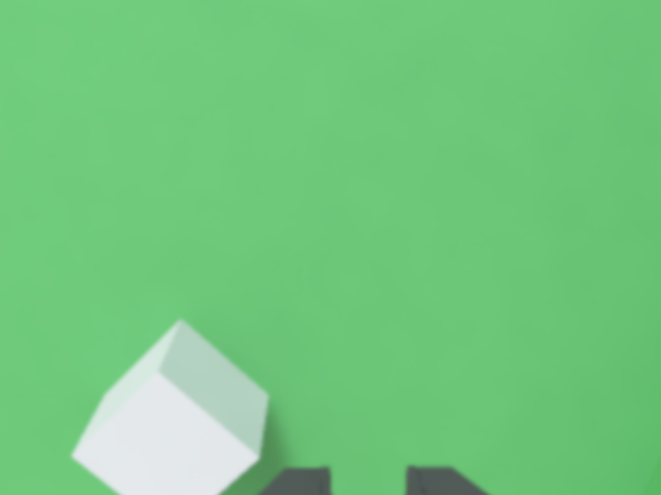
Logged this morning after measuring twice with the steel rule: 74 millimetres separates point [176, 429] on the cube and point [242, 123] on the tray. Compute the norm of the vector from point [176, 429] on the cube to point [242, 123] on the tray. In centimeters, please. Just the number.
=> 7.4
